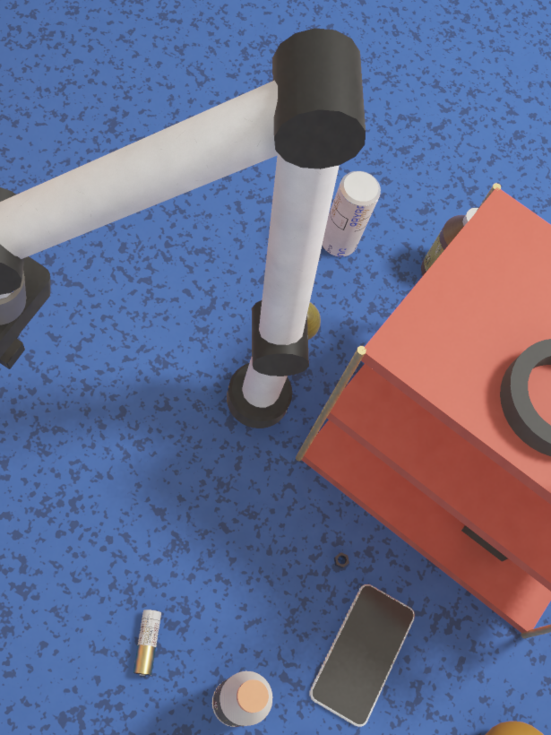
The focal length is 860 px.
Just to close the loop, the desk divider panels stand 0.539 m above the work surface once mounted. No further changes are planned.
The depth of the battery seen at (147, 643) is 0.958 m.
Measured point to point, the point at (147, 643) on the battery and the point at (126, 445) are 0.244 m apart.
